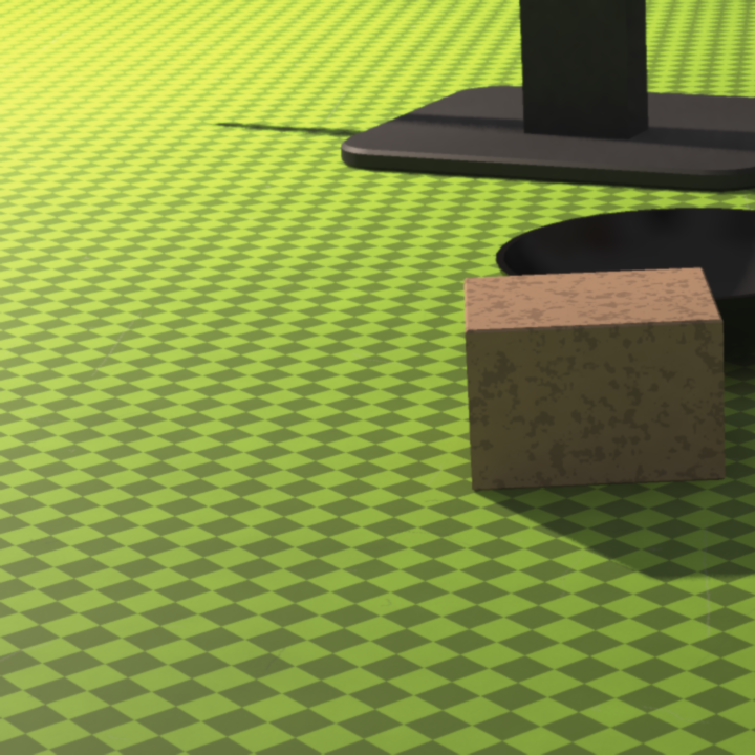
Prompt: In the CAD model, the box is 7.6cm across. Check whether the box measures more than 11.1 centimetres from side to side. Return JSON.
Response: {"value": false}

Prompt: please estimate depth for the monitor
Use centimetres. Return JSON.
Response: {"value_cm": 118.5}

